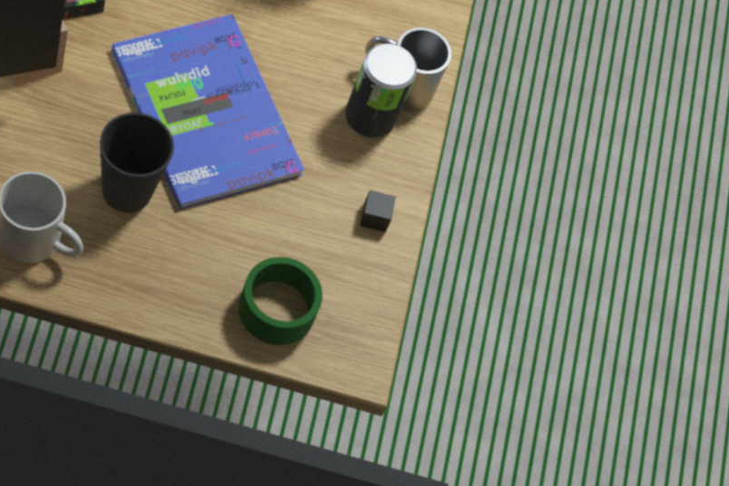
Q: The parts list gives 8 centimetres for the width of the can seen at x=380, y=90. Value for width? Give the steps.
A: Actual span ~ 8.0 cm, as given
No estimate is needed, so the answer is 8.0 cm.
